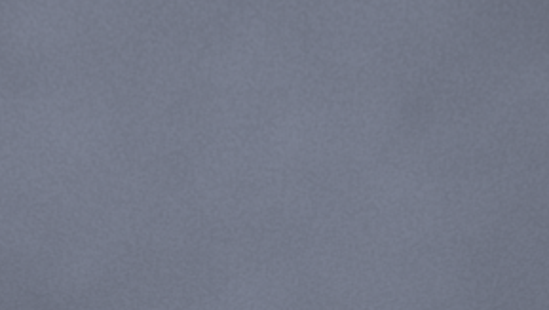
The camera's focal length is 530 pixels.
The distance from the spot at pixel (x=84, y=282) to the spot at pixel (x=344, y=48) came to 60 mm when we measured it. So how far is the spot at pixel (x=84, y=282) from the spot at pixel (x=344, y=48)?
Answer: Based on your figure, 60 mm.
